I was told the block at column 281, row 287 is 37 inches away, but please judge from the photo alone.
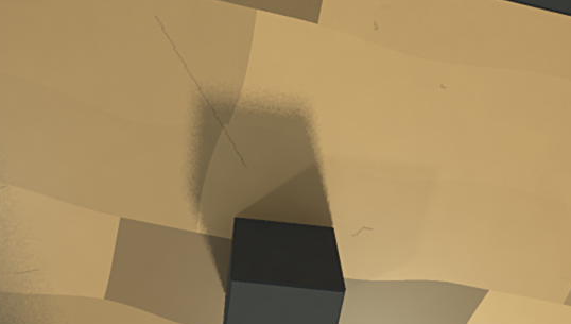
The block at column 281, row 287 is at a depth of 7.9 inches.
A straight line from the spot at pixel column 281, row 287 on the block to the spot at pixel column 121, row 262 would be 2.9 inches long.
